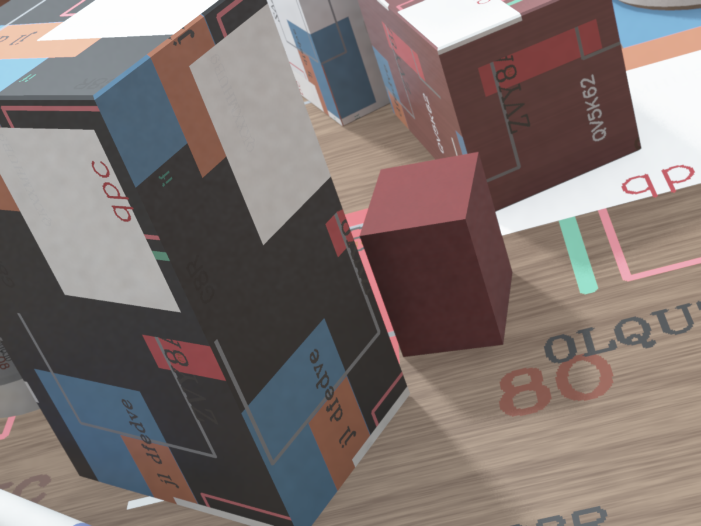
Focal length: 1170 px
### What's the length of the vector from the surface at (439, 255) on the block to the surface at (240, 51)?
0.103 m.

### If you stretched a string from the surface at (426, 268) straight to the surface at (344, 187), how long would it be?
0.144 m.

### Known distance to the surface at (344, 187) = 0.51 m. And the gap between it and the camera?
0.51 m.

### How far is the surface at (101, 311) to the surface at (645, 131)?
0.249 m.

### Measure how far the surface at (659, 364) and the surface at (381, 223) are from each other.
0.096 m.

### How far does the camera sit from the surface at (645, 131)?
0.471 m.

